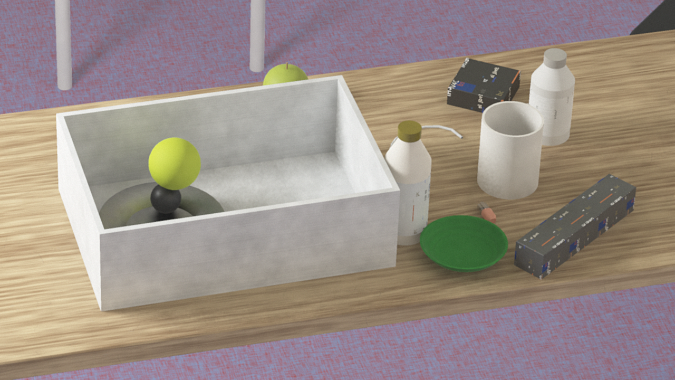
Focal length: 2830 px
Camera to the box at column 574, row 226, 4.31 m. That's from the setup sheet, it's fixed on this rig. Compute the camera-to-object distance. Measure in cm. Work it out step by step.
Distance = 431.0 cm (given)
So the depth is 431.0 cm.
